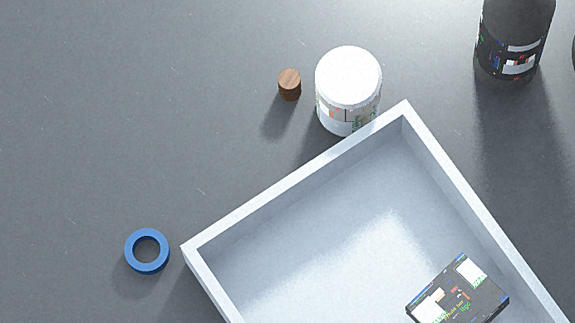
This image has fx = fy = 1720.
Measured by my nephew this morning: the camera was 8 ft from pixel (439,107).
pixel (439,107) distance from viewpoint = 8 ft
